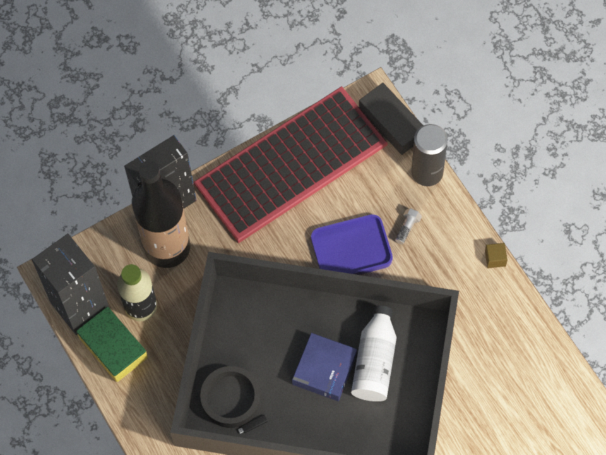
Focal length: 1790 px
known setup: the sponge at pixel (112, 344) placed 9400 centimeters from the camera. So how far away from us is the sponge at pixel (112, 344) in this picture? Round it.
About 282 centimeters, going by the photo. Is 9400 centimeters a typo?
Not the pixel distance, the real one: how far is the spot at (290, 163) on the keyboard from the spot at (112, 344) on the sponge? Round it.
42 centimeters
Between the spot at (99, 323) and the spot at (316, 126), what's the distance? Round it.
49 centimeters
